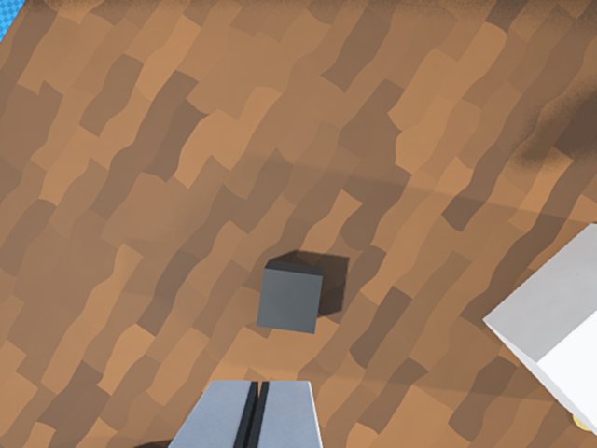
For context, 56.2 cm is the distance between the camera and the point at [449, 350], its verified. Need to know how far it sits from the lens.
56.2 cm
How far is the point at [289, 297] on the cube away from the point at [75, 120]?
28.7 cm
